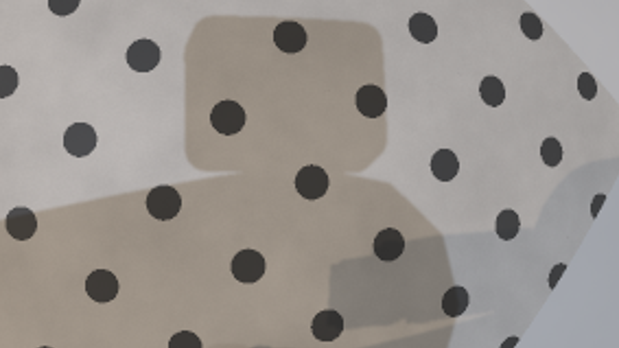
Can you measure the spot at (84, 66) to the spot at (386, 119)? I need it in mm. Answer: Around 127 millimetres.
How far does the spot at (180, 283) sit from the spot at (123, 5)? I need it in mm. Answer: Straight line: 117 millimetres.
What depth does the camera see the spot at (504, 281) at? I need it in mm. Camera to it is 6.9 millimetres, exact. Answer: I think there's been a mix-up: it looks like 237 millimetres, not 6.9 millimetres.
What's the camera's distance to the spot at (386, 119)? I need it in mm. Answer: Around 225 millimetres.
